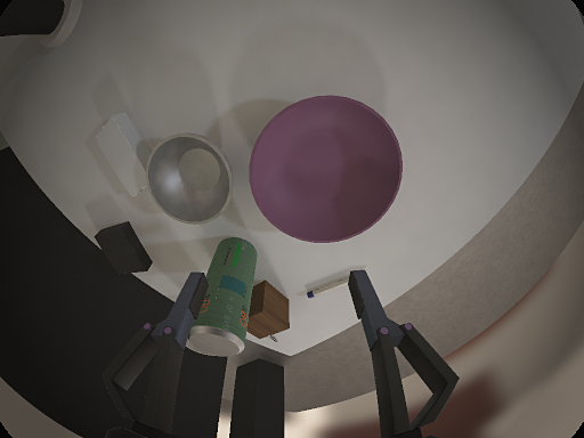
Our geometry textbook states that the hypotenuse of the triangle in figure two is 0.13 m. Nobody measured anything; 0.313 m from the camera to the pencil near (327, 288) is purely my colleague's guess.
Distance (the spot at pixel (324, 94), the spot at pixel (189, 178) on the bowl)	0.164 m
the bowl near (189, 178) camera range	0.221 m
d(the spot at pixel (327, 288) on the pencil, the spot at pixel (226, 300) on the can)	0.169 m
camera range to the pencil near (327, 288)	0.305 m
